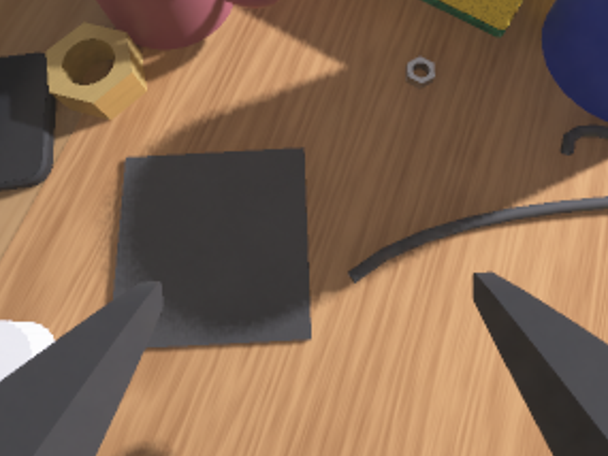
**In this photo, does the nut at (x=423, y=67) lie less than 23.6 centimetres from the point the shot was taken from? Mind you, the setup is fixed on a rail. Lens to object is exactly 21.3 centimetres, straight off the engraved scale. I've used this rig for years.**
yep

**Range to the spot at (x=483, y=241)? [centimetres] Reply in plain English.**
The spot at (x=483, y=241) is at a depth of 20.1 centimetres.

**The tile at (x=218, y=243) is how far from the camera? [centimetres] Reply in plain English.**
The z-distance from the camera to the tile at (x=218, y=243) is 20.5 centimetres.

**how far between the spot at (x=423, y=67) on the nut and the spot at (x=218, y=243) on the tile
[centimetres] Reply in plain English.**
As the crow flies, the spot at (x=423, y=67) on the nut to the spot at (x=218, y=243) on the tile is 11.3 centimetres.

